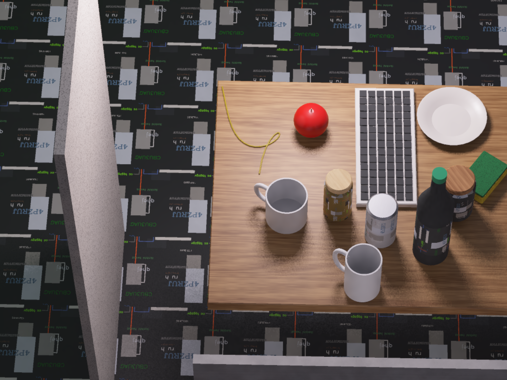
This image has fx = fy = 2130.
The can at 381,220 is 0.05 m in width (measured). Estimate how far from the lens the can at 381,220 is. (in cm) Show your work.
Physical span ≈ 5.0 cm (given)
Opposite edges: (365, 219), (396, 222)
Apparent span = √((396 - 365)² + (222 - 219)²) = 31 px
Distance from the camera = focal length · physical span / apparent span = 2130 · 5.0 / 31 = 343.5 cm
